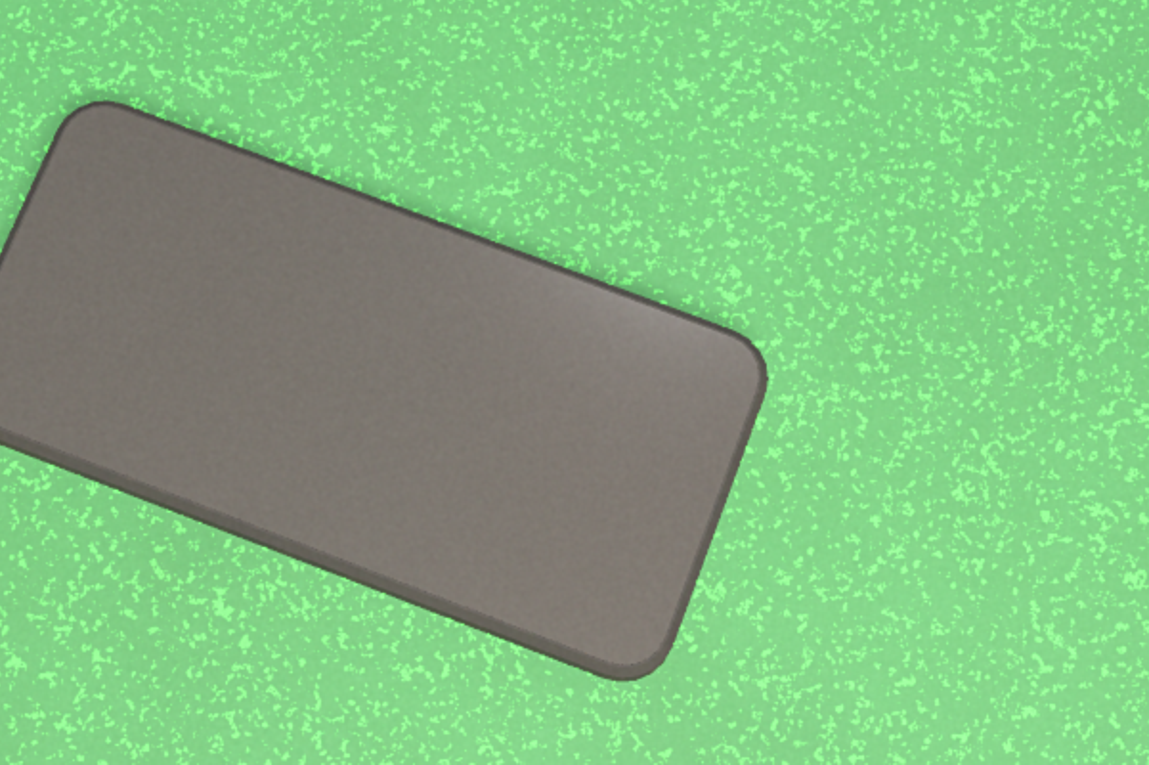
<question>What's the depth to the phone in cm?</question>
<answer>Approx. 50.5 centimetres.</answer>
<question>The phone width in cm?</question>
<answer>Approx. 6.9 centimetres.</answer>
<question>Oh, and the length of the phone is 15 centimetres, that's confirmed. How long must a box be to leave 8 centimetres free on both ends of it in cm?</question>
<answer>31 centimetres.</answer>
